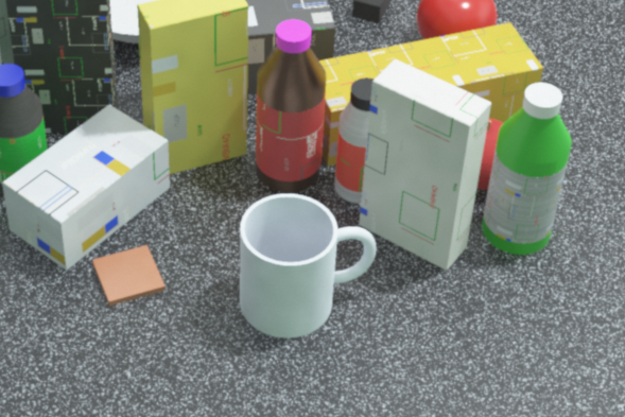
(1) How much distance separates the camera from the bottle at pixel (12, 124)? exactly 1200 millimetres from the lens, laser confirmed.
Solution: 1200 millimetres
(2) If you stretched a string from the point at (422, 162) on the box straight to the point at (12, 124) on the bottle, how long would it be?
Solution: Approx. 354 millimetres
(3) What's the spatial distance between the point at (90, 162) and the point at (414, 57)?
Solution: Approx. 321 millimetres
